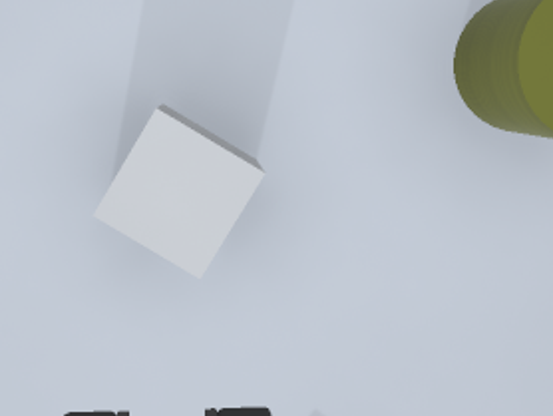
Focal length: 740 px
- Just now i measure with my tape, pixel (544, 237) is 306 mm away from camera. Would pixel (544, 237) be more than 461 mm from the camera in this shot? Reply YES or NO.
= NO
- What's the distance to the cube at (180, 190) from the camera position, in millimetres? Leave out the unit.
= 246
